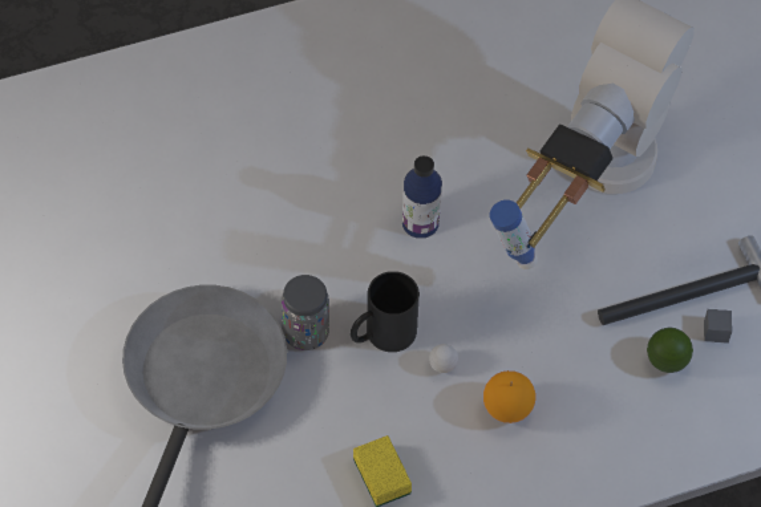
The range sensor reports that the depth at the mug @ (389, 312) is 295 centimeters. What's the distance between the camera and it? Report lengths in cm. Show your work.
Depth ≈ 295.0 cm (your figure)
There's nothing to calculate: the depth is 295.0 cm.
